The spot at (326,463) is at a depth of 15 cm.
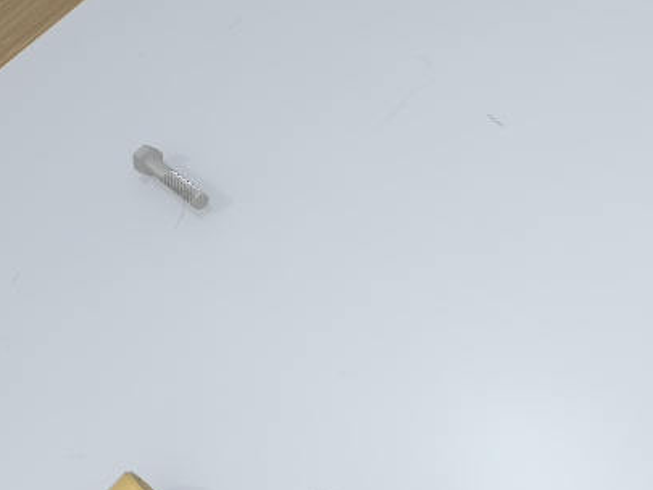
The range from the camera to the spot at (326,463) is 15 cm.
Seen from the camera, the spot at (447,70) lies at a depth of 22 cm.
